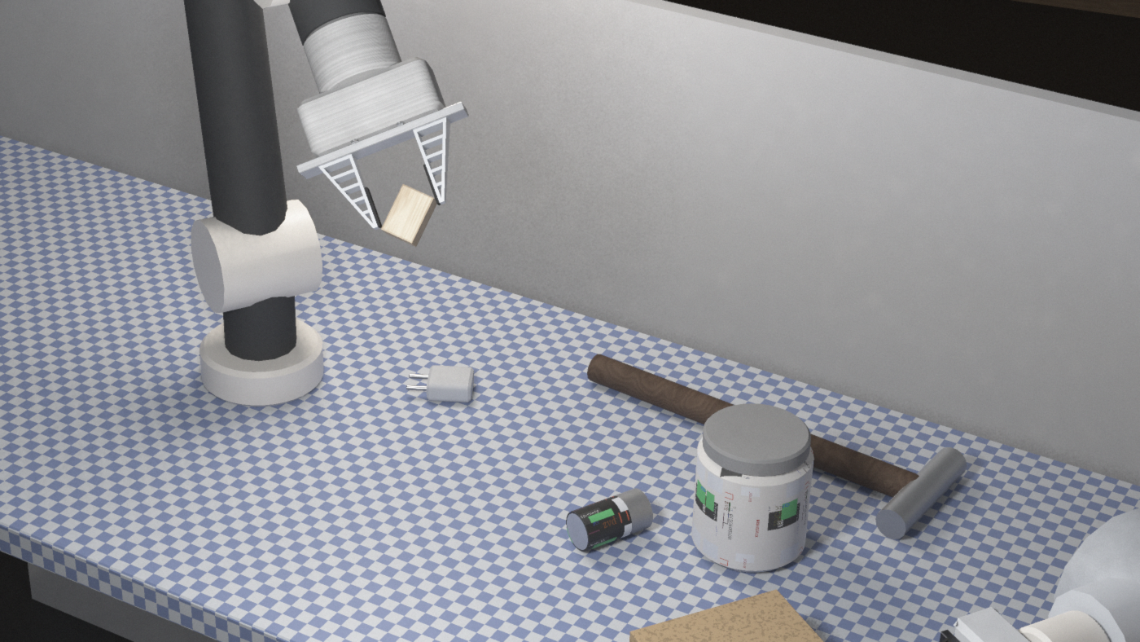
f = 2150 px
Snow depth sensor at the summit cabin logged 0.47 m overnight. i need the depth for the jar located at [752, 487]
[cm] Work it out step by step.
Real size: about 8.8 cm
Opposite edges: (694, 483), (809, 492)
Size in the image = sqrt((809 - 694)^2 + (492 - 483)^2) = 115 px
Distance = focal length * real size / size in the image = 2150 * 8.8 / 115 = 164.5 cm
